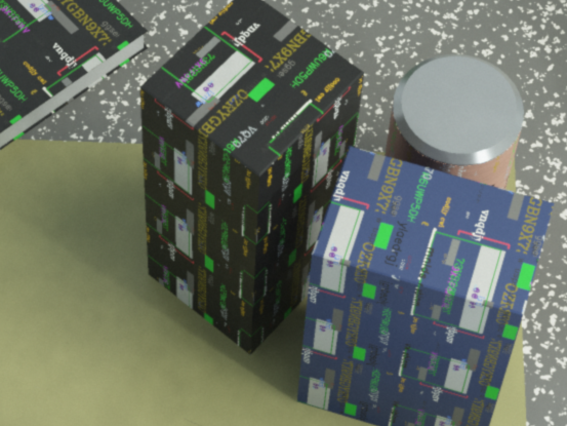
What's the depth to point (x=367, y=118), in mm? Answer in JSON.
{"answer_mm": 1170}
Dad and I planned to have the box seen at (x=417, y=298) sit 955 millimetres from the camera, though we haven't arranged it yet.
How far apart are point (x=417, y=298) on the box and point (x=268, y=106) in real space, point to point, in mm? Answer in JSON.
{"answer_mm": 112}
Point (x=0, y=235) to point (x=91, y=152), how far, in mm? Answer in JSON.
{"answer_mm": 73}
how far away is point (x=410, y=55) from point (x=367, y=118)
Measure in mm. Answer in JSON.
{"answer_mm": 51}
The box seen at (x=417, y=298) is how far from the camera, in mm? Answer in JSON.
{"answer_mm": 942}
